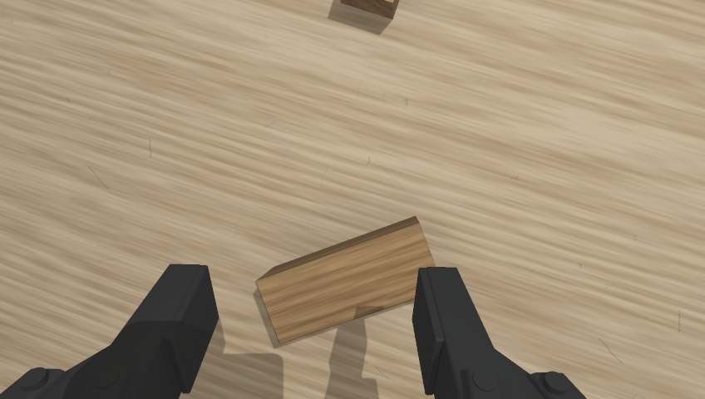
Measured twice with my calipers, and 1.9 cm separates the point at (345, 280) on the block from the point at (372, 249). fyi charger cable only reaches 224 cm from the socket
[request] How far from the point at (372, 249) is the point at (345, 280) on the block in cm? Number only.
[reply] 1.9
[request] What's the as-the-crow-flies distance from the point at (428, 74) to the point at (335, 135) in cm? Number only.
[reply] 5.7
